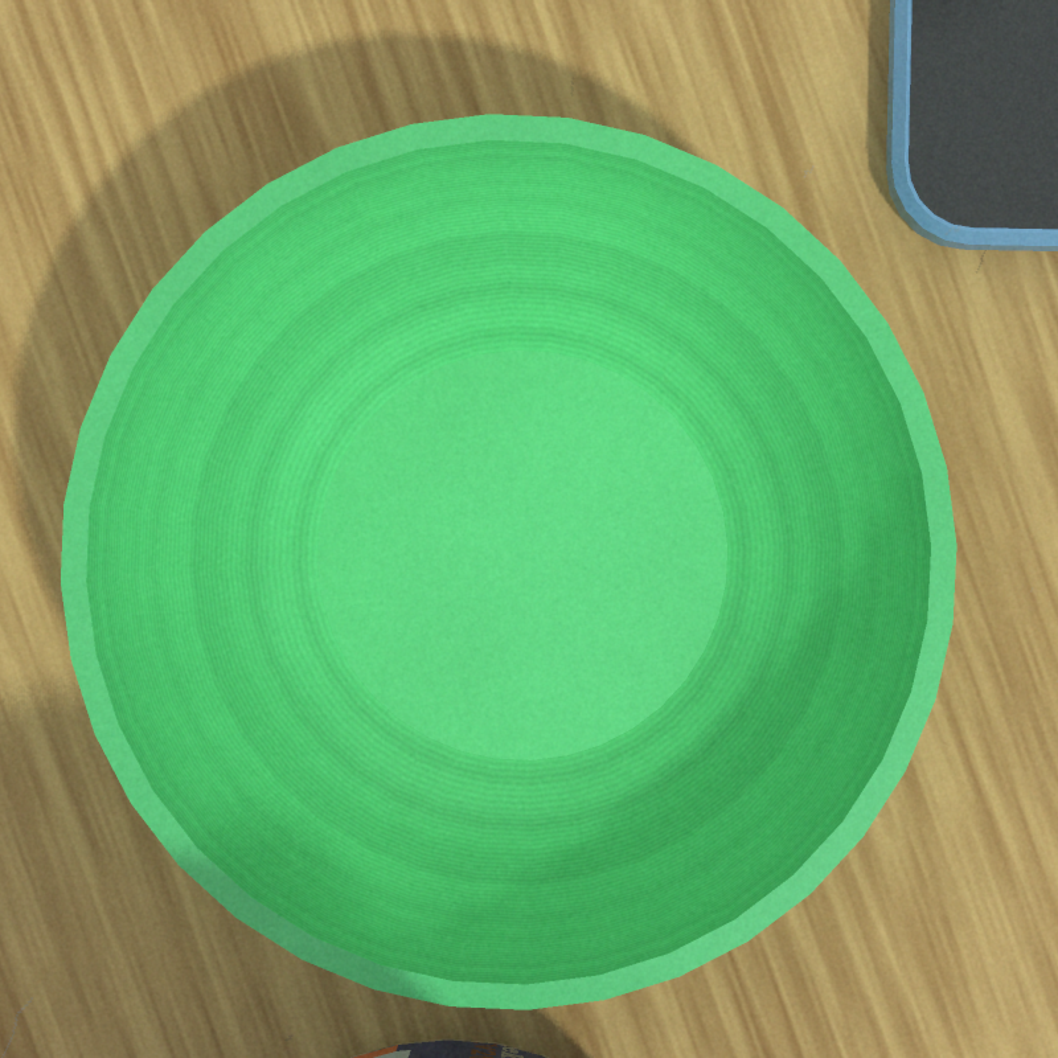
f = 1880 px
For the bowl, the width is 10 cm.
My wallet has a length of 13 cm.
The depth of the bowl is 25 cm.
